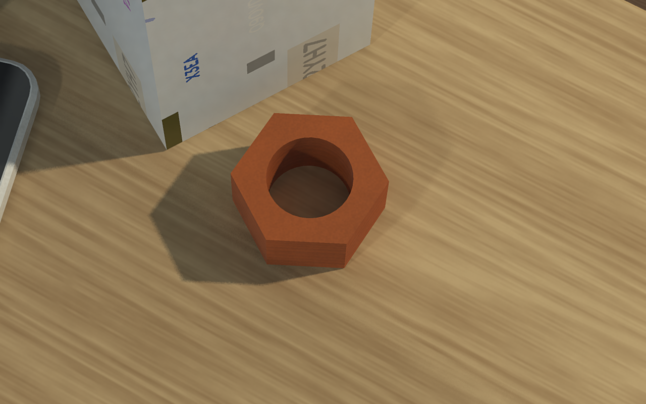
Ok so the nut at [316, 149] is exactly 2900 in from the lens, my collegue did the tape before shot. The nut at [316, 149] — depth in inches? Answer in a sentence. It looks closer to 18.6 in, so I'd double-check that 2900 in.
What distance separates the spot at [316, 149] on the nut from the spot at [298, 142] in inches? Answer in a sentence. That's roughly 0.3 in.
